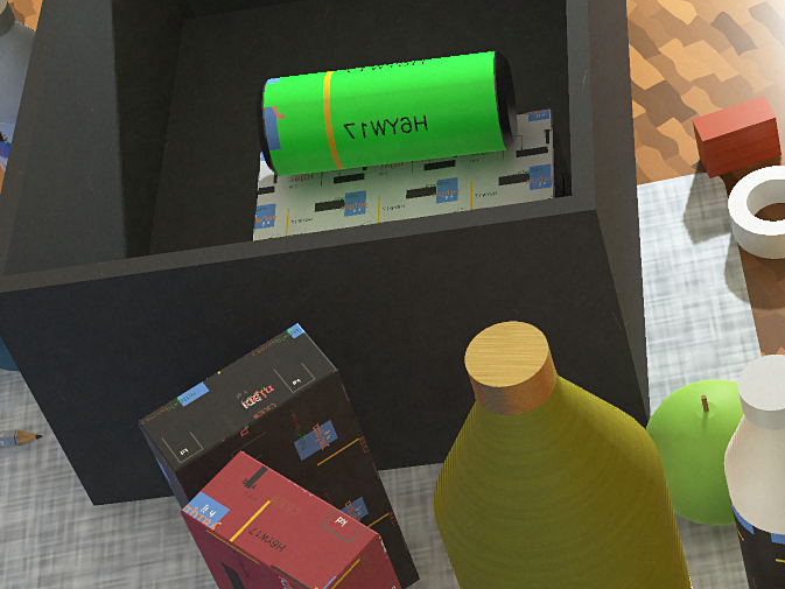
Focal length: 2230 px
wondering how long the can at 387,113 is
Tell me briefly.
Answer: 13.8 cm or so.
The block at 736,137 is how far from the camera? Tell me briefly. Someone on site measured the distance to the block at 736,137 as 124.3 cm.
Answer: The camera is 124.3 cm from the block at 736,137.
